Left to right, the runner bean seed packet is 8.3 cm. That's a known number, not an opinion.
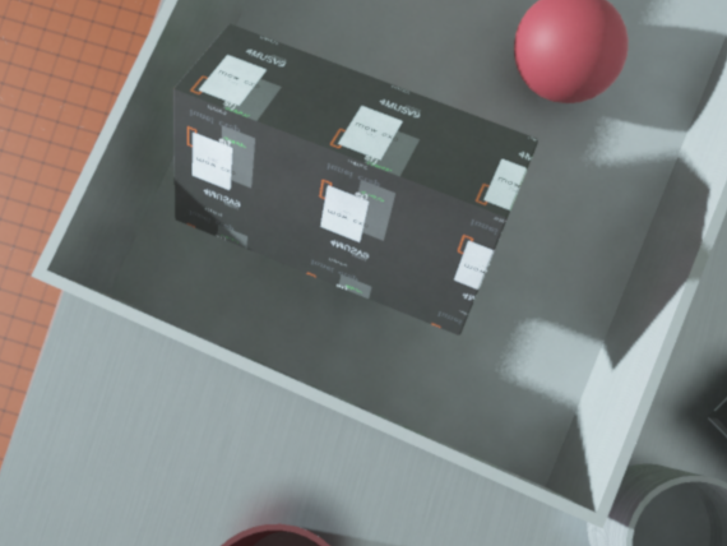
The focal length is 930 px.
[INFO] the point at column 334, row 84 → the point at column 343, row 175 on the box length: 5 cm
